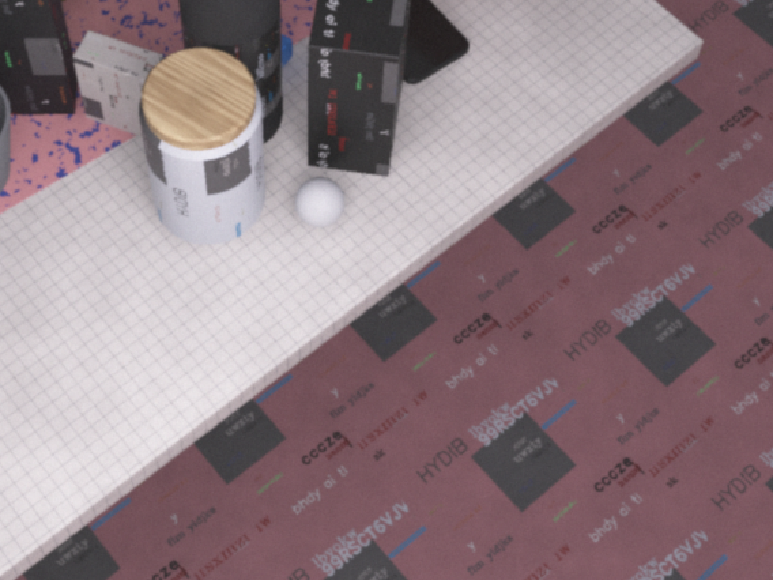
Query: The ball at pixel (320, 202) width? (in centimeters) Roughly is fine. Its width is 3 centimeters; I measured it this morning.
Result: 3 centimeters
